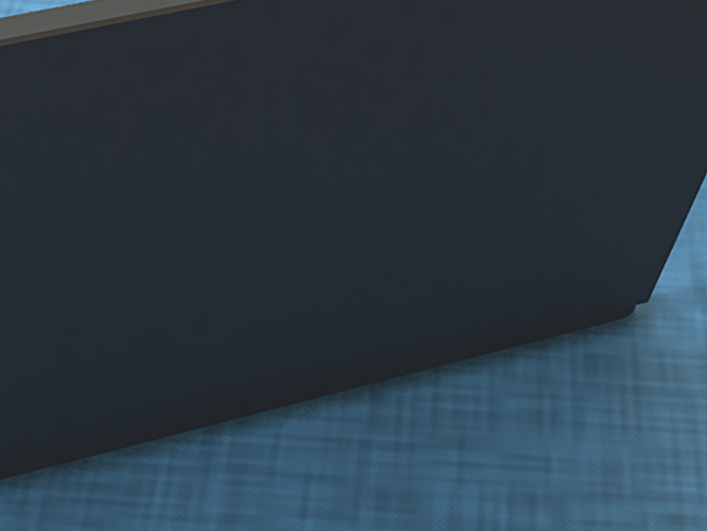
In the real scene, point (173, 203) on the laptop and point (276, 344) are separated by 9.9 centimetres, point to point.
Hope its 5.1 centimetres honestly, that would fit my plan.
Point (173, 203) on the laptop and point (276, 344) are 9.9 centimetres apart.
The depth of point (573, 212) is 60.1 centimetres.
